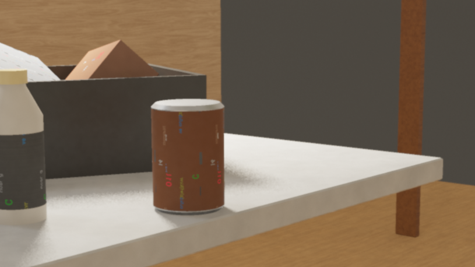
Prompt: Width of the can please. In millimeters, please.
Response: 72

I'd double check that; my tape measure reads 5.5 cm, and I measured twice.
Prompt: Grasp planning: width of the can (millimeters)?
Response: 55

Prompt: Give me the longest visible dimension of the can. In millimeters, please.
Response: 88

